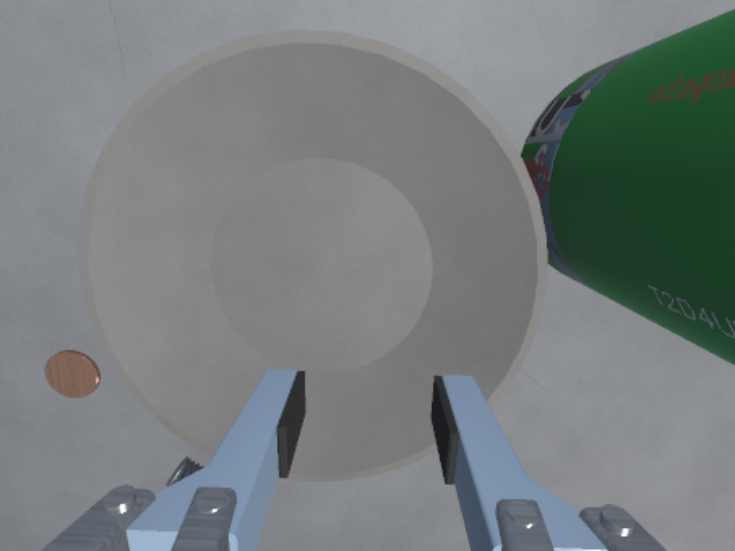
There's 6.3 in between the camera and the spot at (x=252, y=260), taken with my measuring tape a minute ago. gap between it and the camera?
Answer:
6.3 in
